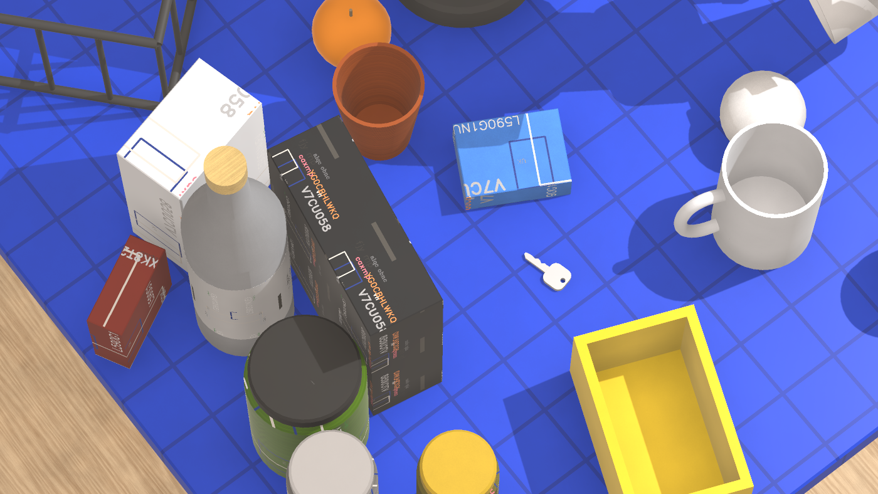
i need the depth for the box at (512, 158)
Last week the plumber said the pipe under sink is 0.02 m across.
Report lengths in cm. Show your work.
Physical size ≈ 8.4 cm
Endpoints: (457, 167), (565, 150)
Size in pixels = sqrt((565 - 457)^2 + (167 - 150)^2) = 109 px
Focal length ≈ 3690 px
Depth = focal length * physical size / size in pixels = 3690 * 8.4 / 109 = 284.4 cm
